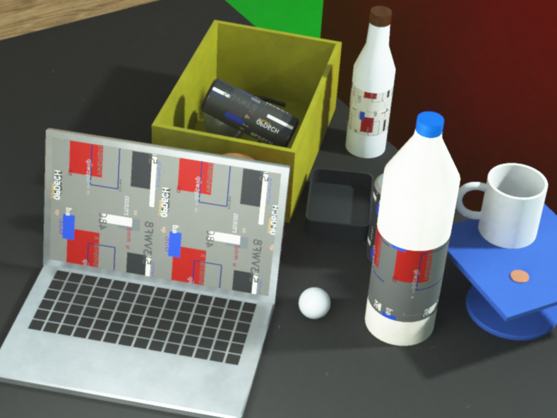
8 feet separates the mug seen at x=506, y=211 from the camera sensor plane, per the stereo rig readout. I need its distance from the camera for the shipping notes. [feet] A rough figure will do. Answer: 8 feet
